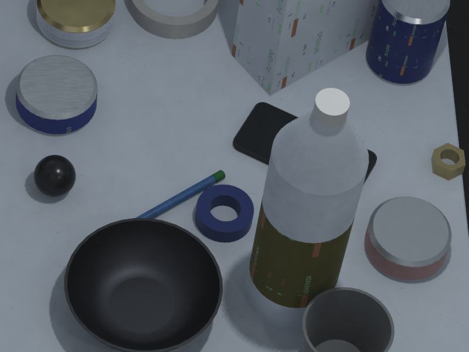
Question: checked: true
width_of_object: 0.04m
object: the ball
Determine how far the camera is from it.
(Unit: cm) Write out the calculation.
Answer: Real size ≈ 4.0 cm (from the question)
Edge pixels: (33, 176), (75, 176)
Apparent size = 75 - 33 = 42 px
Focal length ≈ 1840 px
Depth = focal length · real size / apparent size = 1840 · 4.0 / 42 = 175.2 cm
